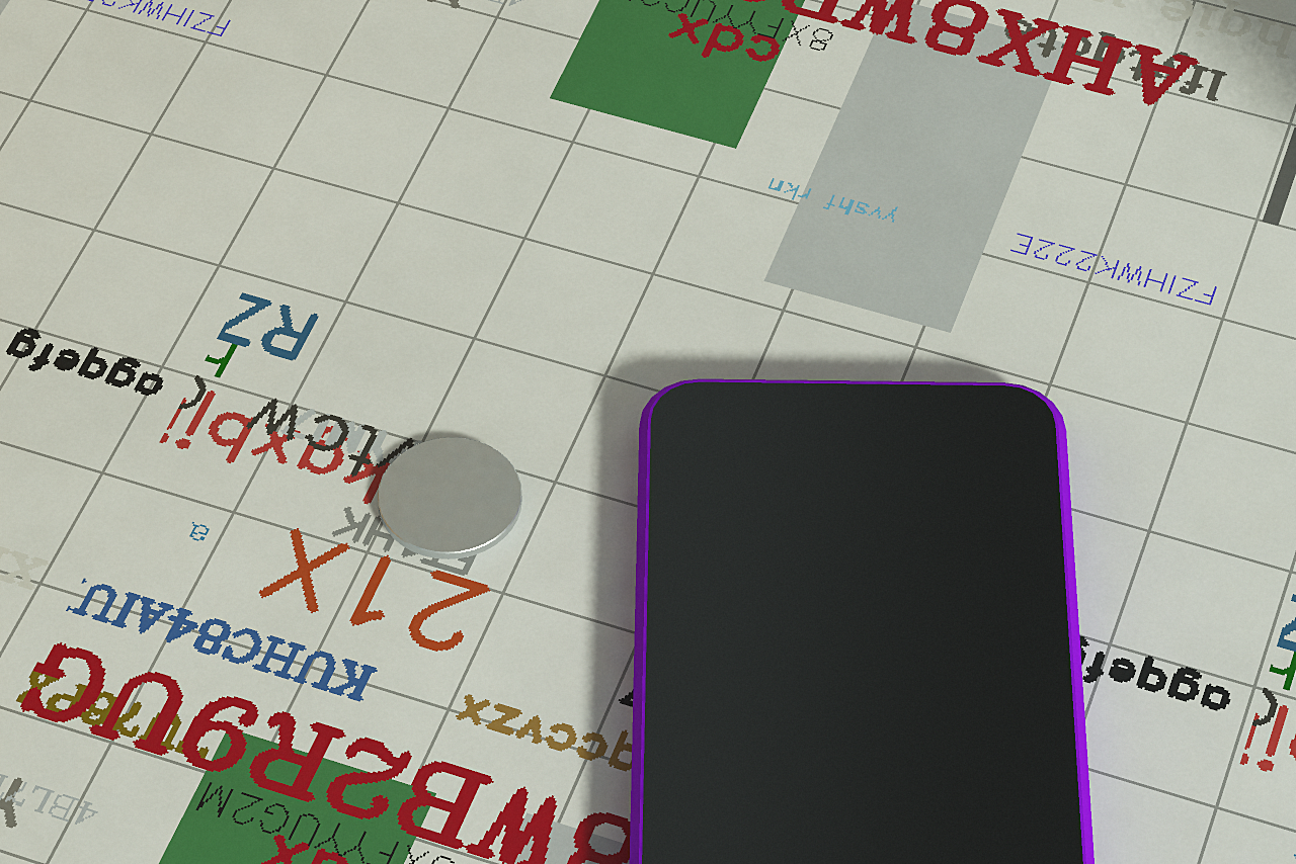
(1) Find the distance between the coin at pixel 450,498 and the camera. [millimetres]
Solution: approximately 630 millimeters
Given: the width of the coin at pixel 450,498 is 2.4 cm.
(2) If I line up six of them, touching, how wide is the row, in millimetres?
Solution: 144 millimeters
